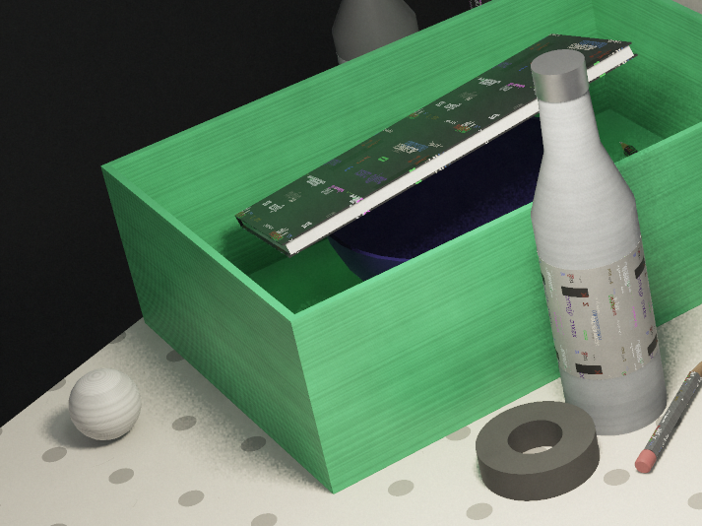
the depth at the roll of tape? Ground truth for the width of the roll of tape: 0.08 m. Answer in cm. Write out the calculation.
True span = 8.0 cm, as given
Opposite edges: (479, 462), (597, 439)
Span in the image = sqrt((597 - 479)^2 + (462 - 439)^2) = 120 px
Focal length: about 2390 px
Depth = focal length * true span / span in the image = 2390 * 8.0 / 120 = 159.3 cm
